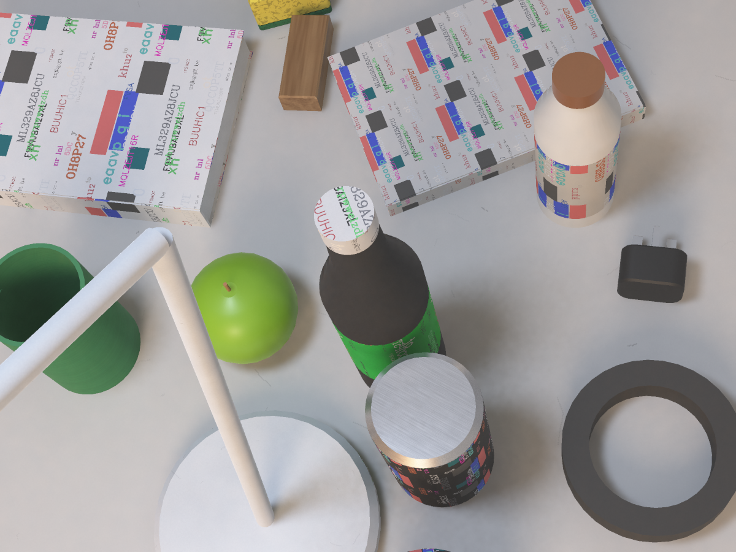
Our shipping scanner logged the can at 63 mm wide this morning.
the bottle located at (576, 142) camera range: 704 mm.
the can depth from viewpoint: 649 mm.
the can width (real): 63 mm.
